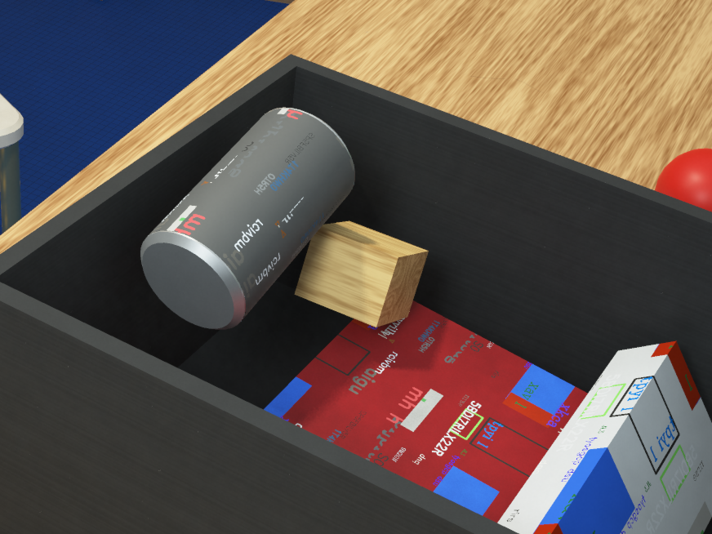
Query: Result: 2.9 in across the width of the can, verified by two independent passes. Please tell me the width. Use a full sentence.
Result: The can has a width of 2.9 in.
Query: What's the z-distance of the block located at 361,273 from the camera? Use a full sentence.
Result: The camera sees the block located at 361,273 at a depth of 35.7 in.
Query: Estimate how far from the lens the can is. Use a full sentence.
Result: The z-distance from the camera to the can is 32.8 in.
